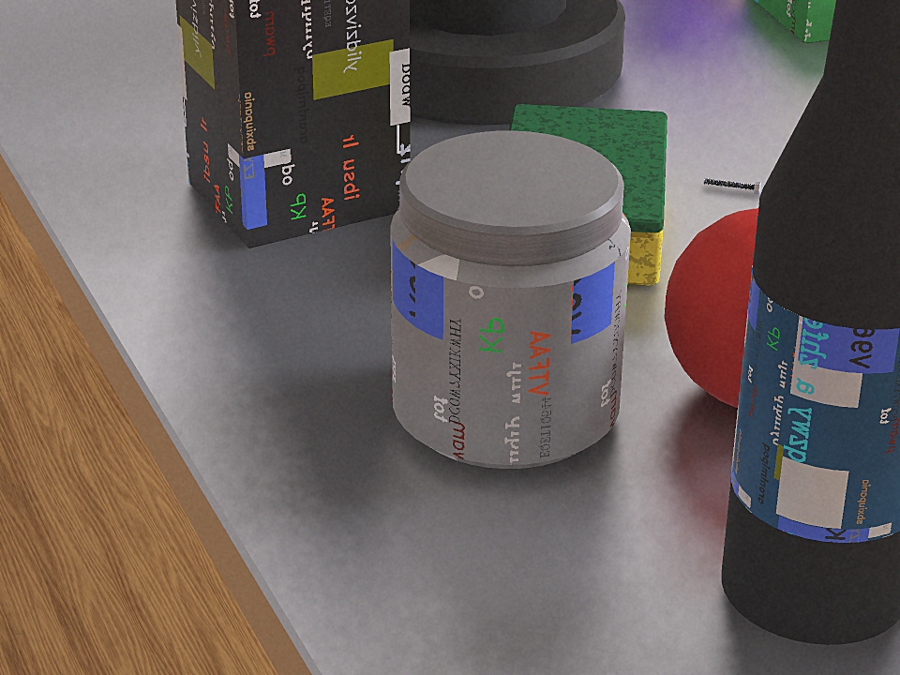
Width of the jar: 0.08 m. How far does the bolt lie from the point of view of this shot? 0.851 m
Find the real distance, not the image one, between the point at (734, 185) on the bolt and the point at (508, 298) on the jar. 0.254 m
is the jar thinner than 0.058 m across No
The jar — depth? 0.626 m
